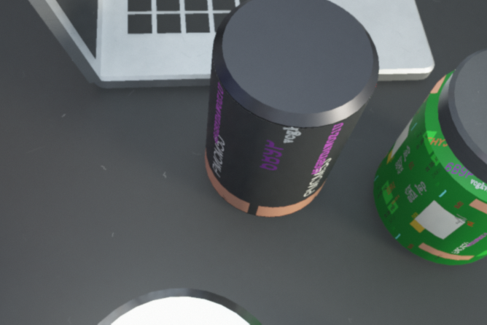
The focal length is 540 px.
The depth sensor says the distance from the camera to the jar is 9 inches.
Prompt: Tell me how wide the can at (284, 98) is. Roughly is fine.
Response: 3 inches

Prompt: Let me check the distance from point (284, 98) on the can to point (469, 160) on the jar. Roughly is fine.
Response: It comes to 3 inches.

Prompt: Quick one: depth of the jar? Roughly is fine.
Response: The stated value is 9 inches.

